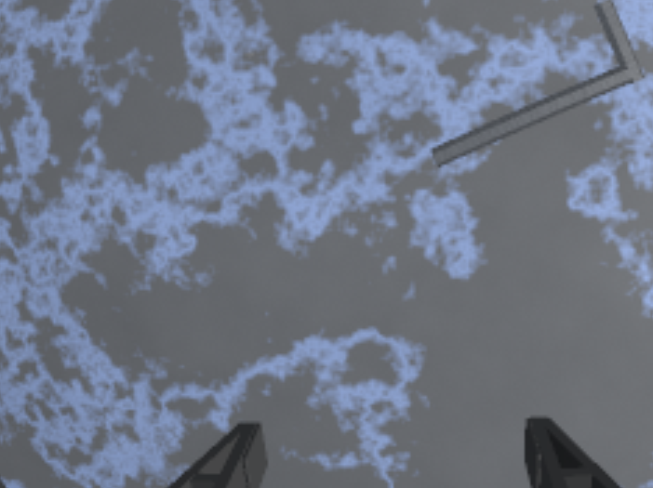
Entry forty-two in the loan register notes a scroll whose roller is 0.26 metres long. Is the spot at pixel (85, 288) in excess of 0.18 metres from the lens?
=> Yep.
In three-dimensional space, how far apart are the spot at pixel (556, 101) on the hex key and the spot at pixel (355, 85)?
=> The distance from the spot at pixel (556, 101) on the hex key to the spot at pixel (355, 85) is 0.065 metres.
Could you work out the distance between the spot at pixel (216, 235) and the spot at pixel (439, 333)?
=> In the real scene, the spot at pixel (216, 235) and the spot at pixel (439, 333) are separated by 0.086 metres, point to point.
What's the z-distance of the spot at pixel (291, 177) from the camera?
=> Measured from the camera, the spot at pixel (291, 177) is 0.219 metres away.
